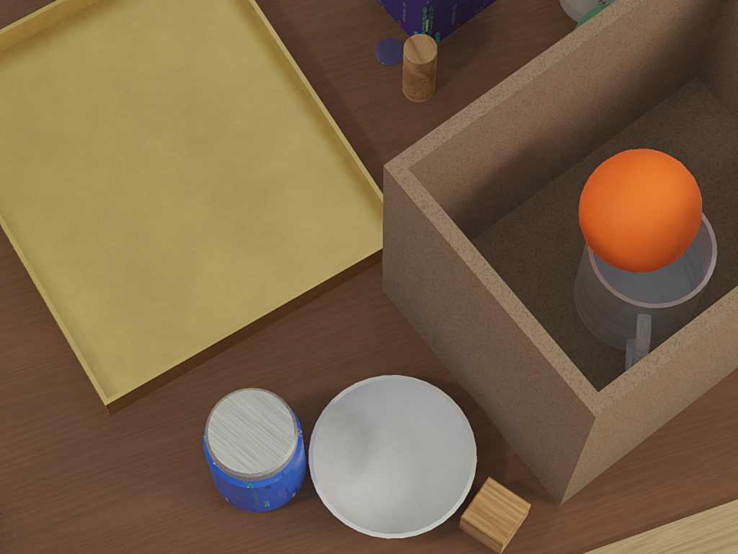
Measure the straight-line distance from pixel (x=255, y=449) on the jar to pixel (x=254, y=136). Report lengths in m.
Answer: 0.279
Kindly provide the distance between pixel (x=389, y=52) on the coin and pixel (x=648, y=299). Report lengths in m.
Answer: 0.272
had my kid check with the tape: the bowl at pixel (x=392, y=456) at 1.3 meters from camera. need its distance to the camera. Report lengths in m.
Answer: 1.3
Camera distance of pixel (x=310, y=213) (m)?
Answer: 1.366
